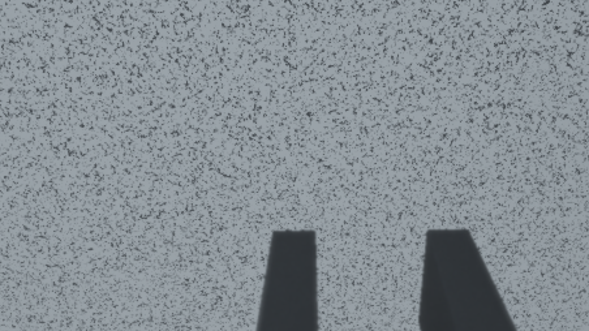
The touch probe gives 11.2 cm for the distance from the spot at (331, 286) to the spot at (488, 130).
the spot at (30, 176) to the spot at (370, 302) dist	17.8 cm
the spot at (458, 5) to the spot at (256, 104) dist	9.7 cm
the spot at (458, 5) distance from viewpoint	28.6 cm
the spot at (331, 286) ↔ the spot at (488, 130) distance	11.2 cm
